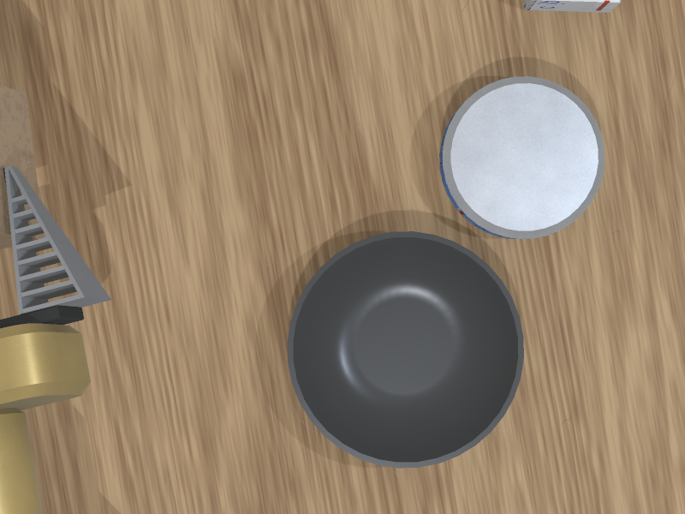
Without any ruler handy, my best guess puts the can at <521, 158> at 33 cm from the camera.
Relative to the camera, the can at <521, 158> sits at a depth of 84.2 cm.
